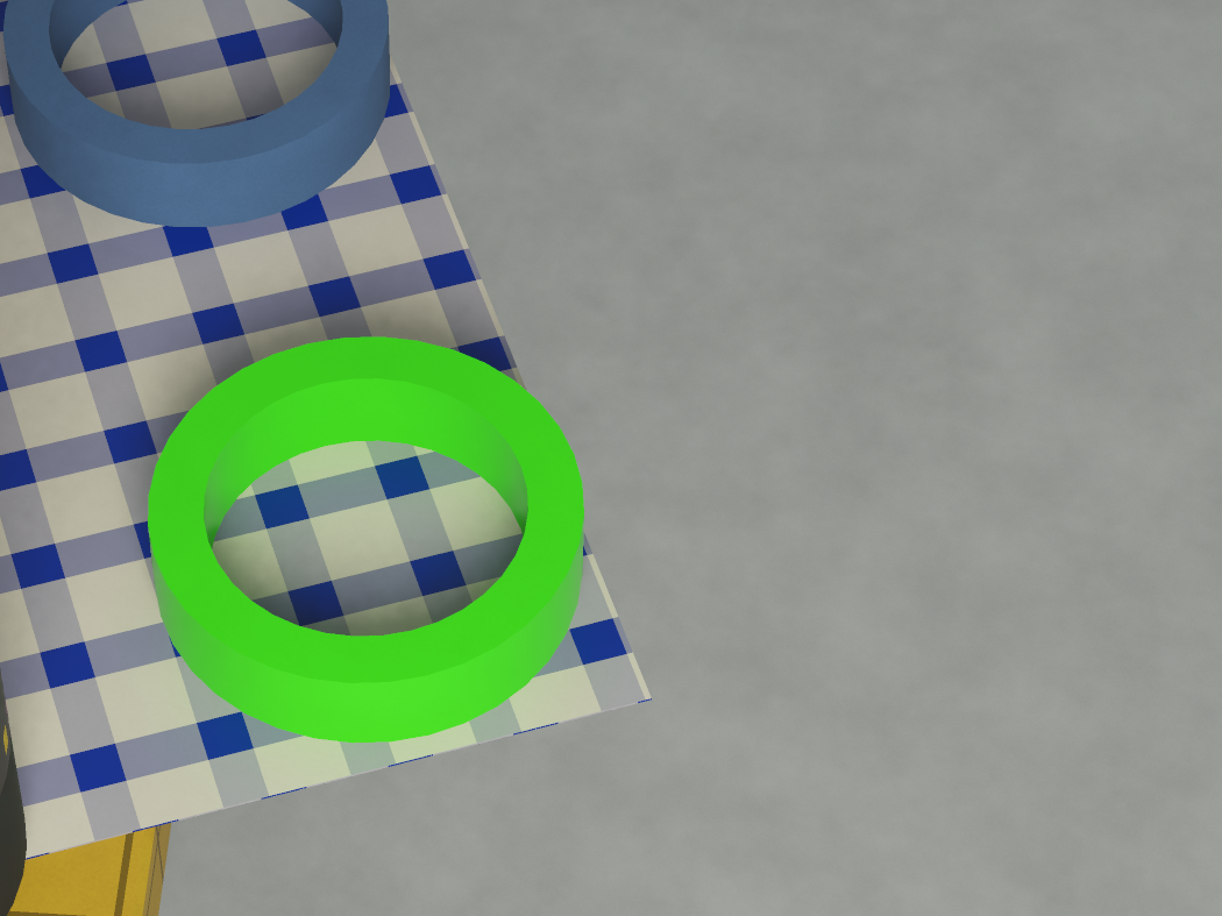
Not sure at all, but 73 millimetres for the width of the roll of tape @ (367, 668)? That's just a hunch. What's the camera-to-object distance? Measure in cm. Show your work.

True size ≈ 10.1 cm
Endpoints: (149, 539), (582, 539)
Size in pixels = 582 - 149 = 433 px
Focal length ≈ 4000 px
Distance = focal length * true size / size in pixels = 4000 * 10.1 / 433 = 93.3 cm
